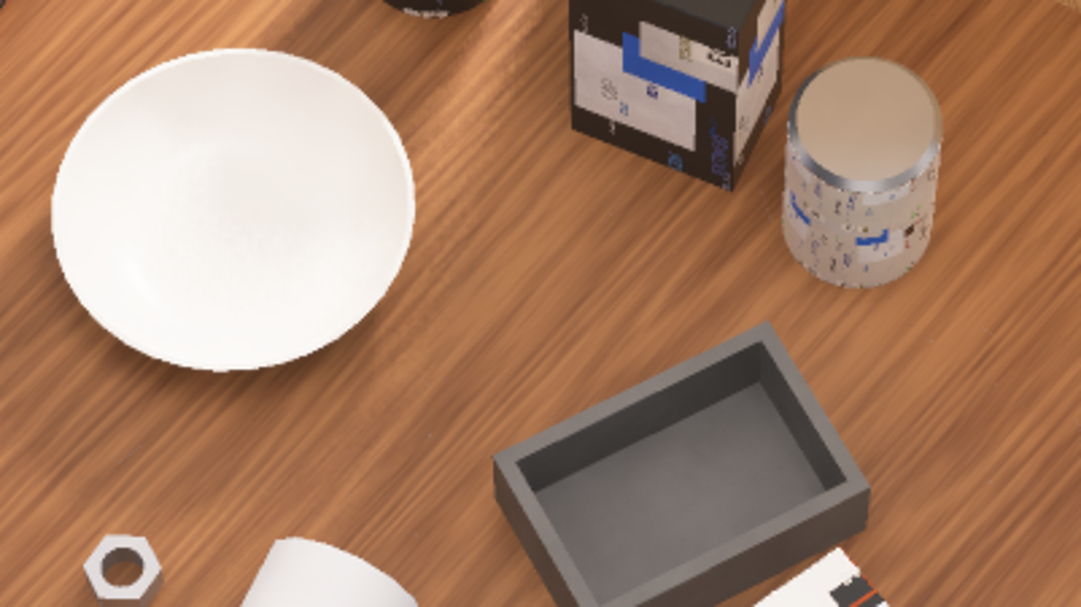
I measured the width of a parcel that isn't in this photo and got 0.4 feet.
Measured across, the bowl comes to 0.6 feet.
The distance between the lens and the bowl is 8.3 feet.
